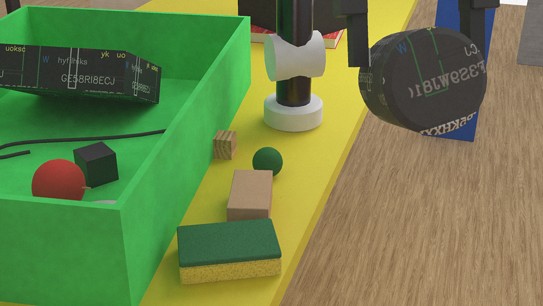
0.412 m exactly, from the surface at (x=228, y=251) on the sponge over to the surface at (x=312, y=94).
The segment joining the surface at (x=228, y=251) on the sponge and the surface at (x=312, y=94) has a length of 0.412 m.
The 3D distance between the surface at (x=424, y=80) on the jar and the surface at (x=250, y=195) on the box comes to 0.282 m.
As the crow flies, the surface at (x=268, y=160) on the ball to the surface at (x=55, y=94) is 0.411 m.
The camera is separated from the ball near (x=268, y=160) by 0.832 m.
